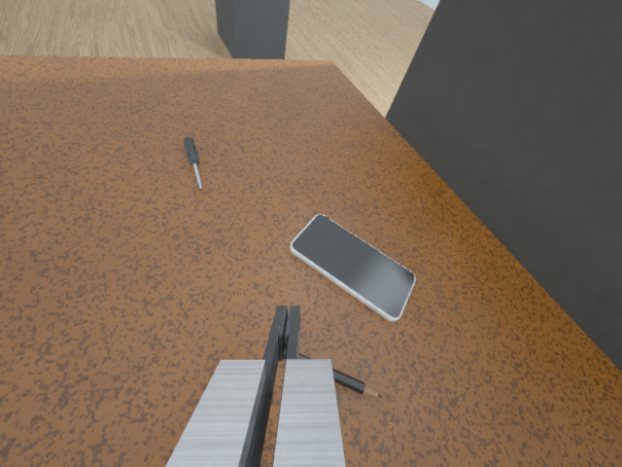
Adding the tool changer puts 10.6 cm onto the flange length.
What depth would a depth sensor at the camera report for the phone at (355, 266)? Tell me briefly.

Looks like 28.3 cm.

